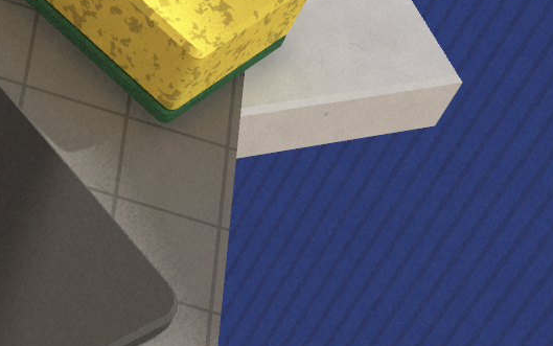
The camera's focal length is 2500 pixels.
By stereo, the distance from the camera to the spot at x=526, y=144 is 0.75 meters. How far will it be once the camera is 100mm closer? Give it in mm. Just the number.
650
